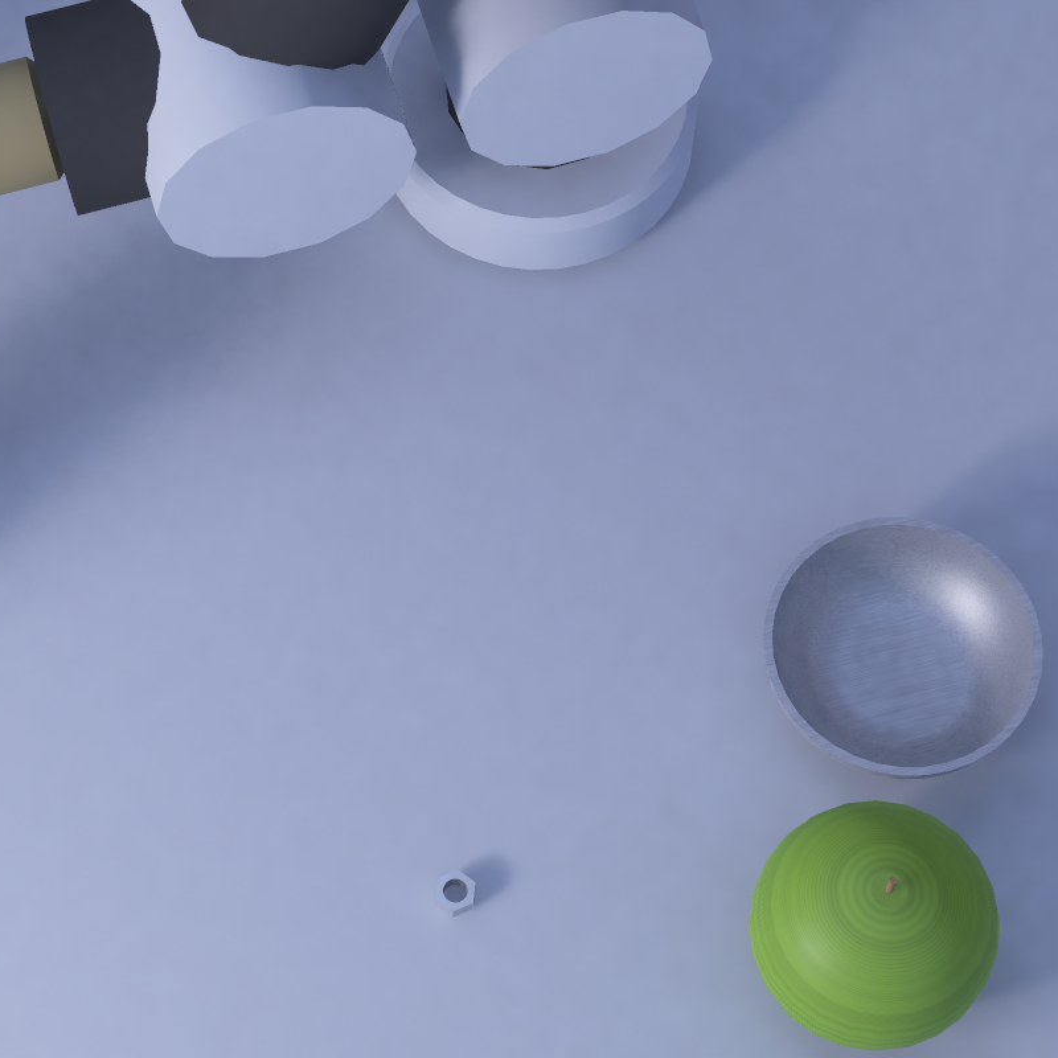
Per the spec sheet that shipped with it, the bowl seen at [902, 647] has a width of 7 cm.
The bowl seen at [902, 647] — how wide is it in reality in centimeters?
7
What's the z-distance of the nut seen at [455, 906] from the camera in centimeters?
76.8
